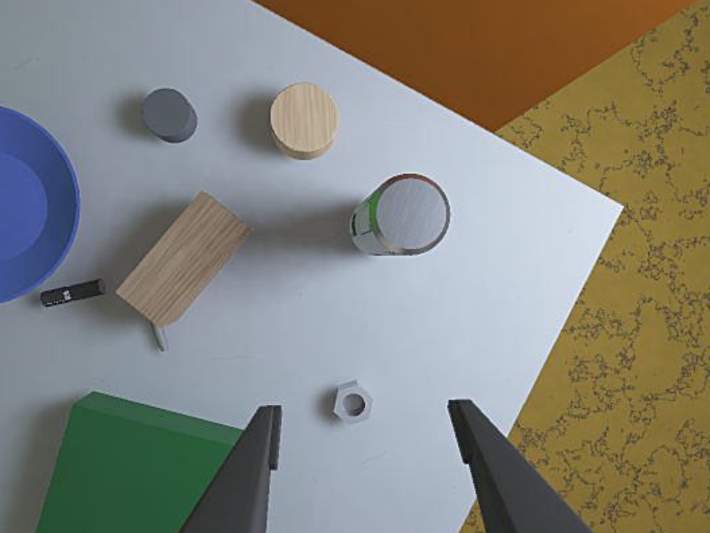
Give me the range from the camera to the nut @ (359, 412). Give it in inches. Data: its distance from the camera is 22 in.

22 in, as you mentioned.

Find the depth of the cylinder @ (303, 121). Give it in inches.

20.1 in.

